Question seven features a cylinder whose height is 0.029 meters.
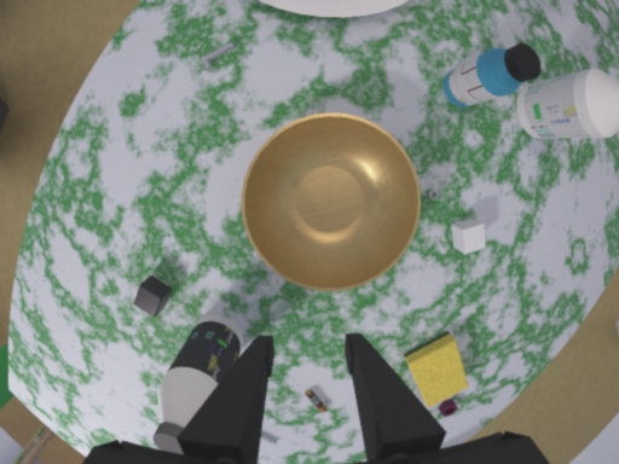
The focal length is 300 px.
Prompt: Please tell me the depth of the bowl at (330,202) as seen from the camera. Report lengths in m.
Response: 0.291

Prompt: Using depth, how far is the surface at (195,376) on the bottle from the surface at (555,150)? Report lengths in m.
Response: 0.481

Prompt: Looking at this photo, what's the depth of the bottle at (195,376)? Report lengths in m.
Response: 0.219

